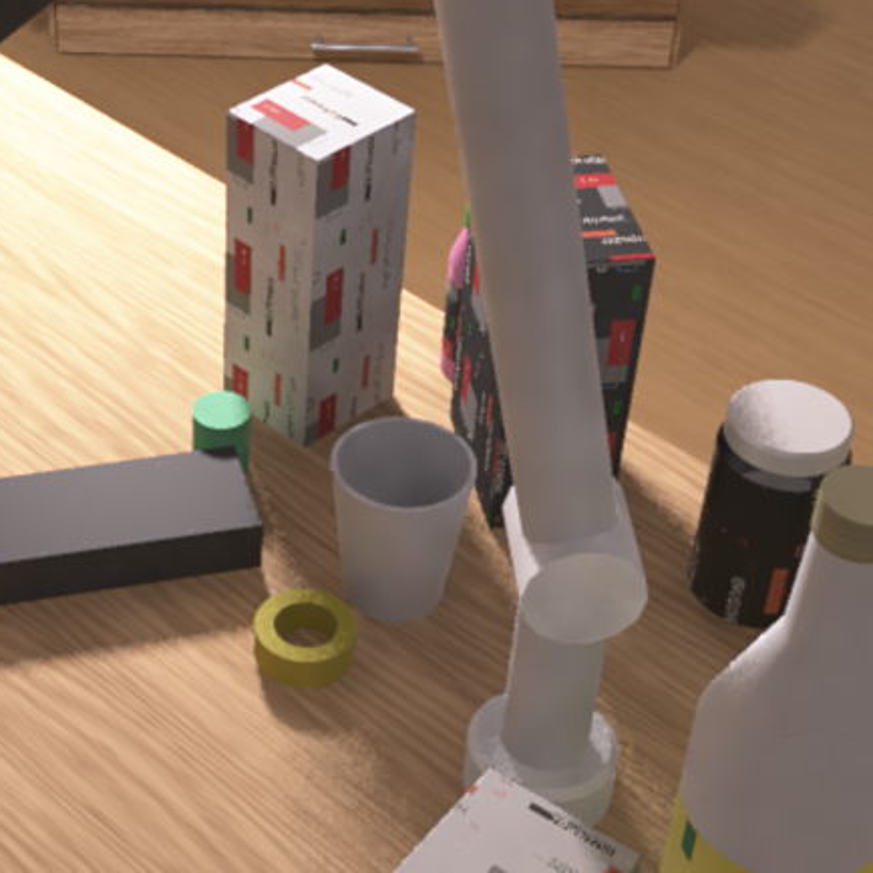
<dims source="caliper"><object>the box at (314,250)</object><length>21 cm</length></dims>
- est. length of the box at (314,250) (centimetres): 21
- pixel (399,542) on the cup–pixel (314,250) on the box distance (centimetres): 16.6
